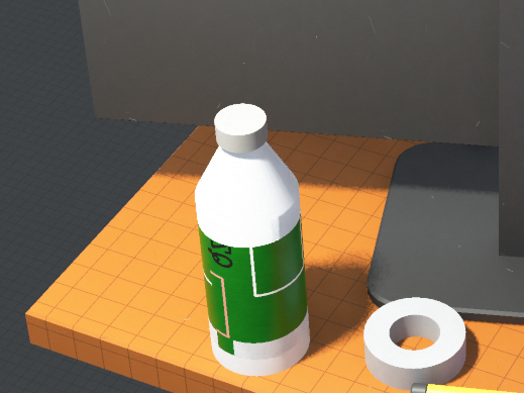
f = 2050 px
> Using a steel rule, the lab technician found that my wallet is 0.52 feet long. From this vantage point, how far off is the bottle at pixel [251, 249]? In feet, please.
Approximately 4 feet.
